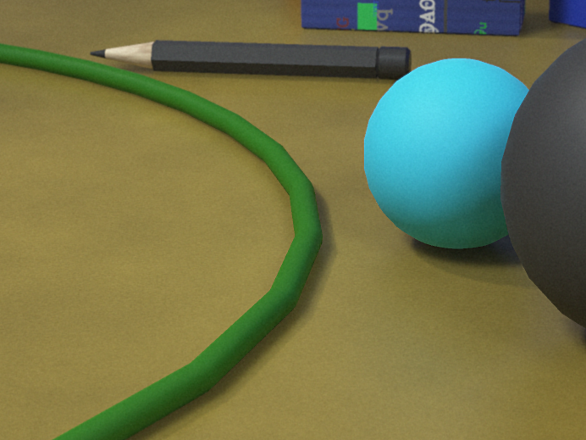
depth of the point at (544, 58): 48cm
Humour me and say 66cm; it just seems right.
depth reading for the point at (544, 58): 48cm
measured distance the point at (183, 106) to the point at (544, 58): 12cm
